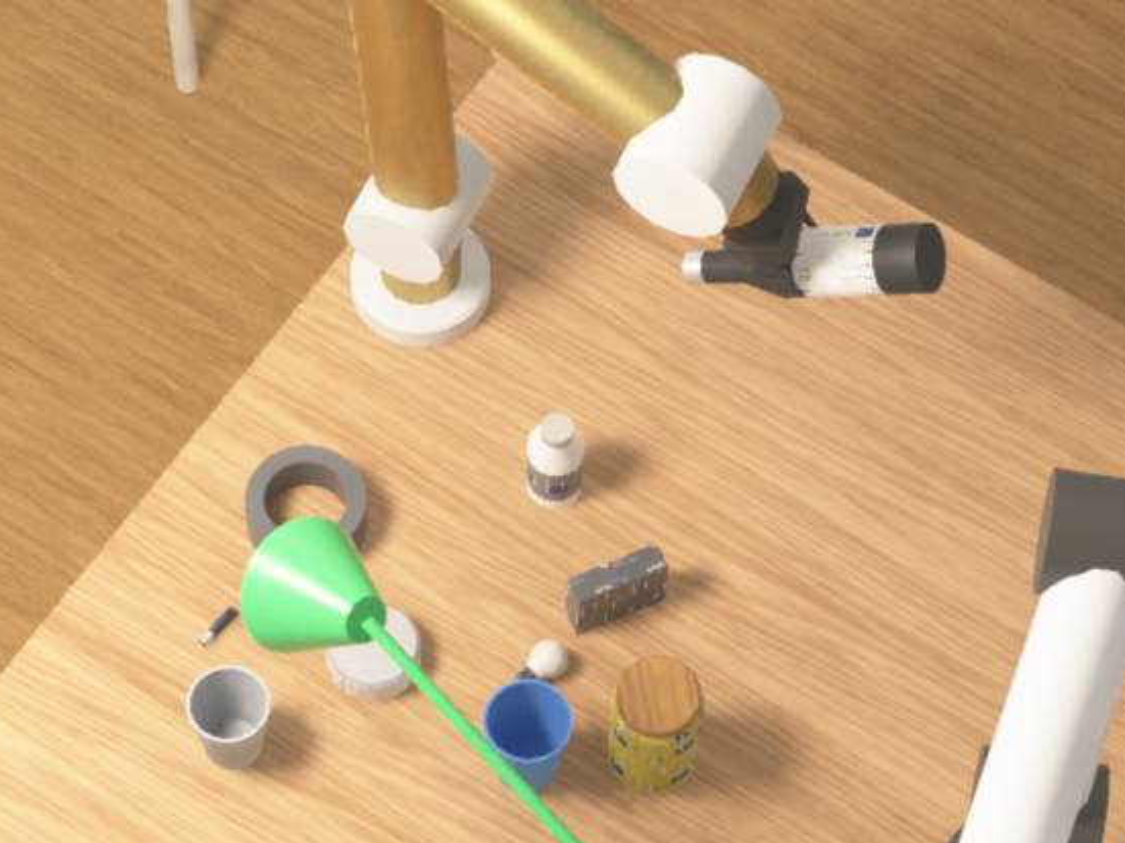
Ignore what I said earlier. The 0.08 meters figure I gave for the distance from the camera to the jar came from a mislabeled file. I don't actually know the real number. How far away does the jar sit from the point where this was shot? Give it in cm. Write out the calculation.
Actual size ≈ 7.6 cm
Endpoints: (611, 717), (698, 730)
Size in pixels = √((698 − 611)² + (730 − 717)²) = 88 px
Focal length ≈ 3740 px
Depth = focal length × actual size ÷ size in pixels = 3740 × 7.6 ÷ 88 = 323.0 cm
